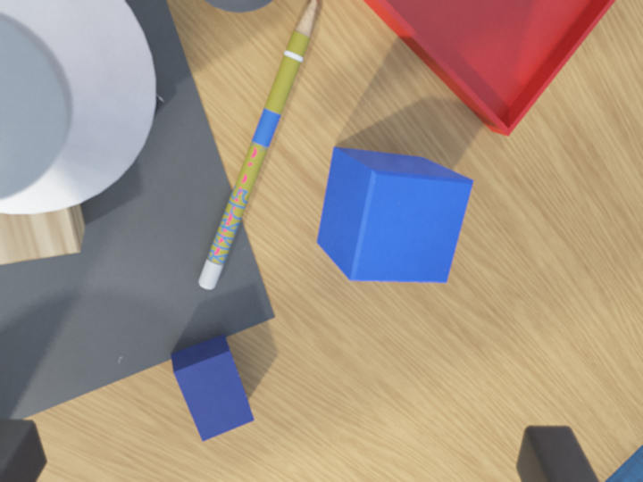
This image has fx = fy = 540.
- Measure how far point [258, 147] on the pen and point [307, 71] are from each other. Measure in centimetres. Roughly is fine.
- ~4 cm.
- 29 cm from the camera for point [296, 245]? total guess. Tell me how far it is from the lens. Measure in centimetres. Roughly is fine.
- ~27 cm.
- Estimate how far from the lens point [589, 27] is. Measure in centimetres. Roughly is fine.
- ~26 cm.
